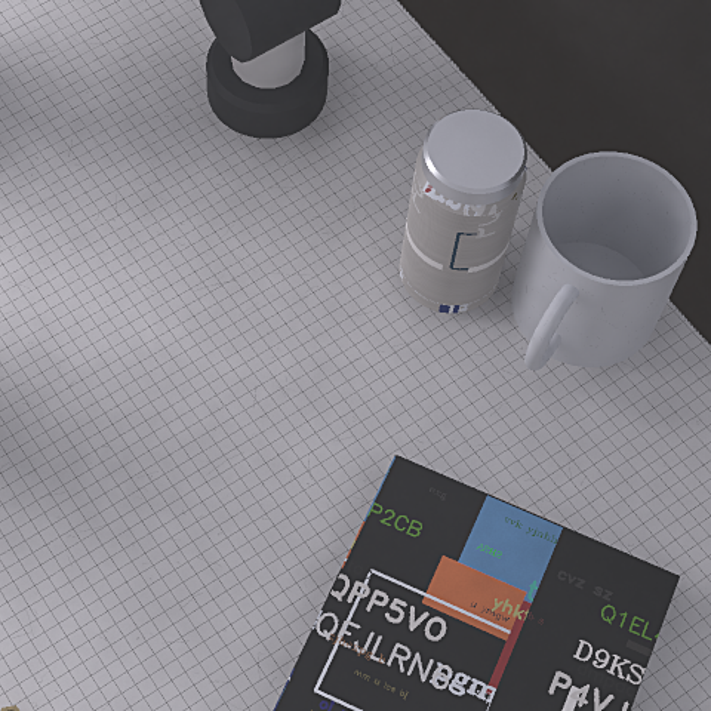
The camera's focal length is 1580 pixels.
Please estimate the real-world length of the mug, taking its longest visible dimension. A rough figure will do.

13 centimetres end to end.

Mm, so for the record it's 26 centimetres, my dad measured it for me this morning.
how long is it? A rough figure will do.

The answer is 26 centimetres.

